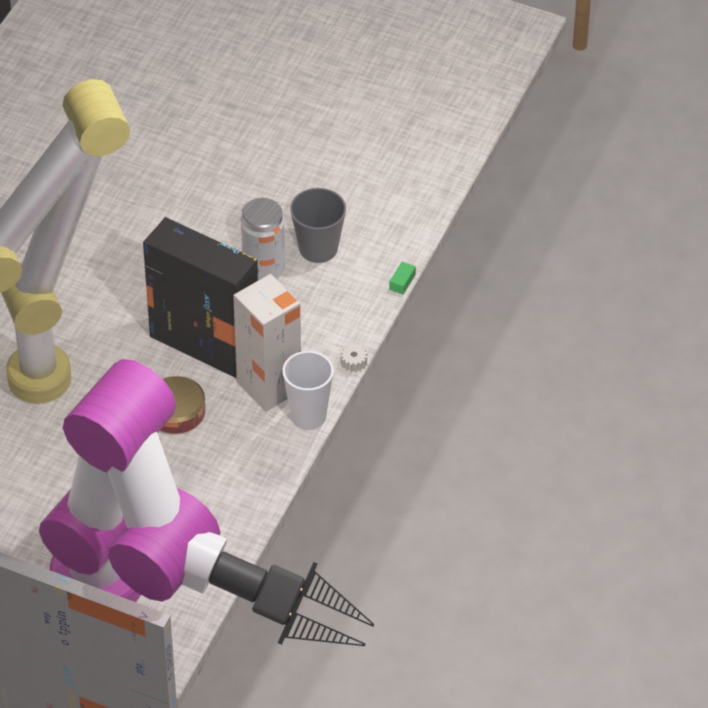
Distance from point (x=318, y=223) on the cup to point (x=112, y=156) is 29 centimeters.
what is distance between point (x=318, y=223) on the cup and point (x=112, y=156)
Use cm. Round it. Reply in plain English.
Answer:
Point (x=318, y=223) on the cup and point (x=112, y=156) are 29 centimeters apart.
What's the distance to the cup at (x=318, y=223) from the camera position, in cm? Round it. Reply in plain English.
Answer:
The depth at the cup at (x=318, y=223) is 373 centimeters.
